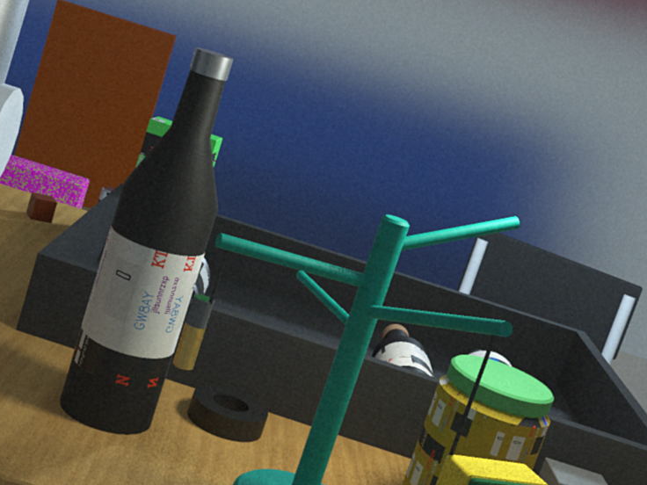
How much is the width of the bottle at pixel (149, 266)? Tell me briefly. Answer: Something like 7.3 cm.
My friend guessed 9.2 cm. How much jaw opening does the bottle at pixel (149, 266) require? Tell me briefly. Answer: About 7.3 cm.
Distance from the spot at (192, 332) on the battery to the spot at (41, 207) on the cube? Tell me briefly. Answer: It comes to 68.4 cm.
